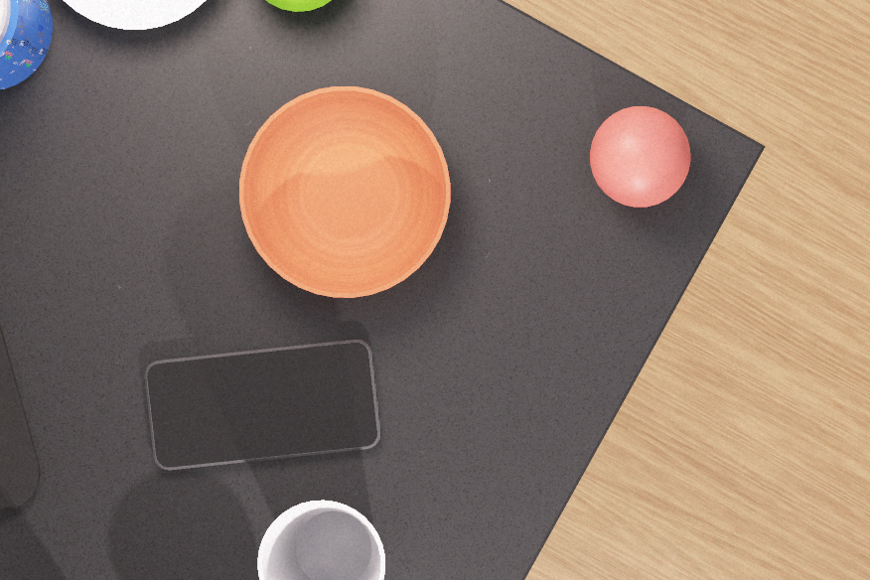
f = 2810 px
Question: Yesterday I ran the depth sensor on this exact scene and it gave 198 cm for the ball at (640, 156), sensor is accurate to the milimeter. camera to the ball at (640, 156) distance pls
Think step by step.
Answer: Depth ≈ 198.0 cm (as stated)
So the depth is 198.0 cm.
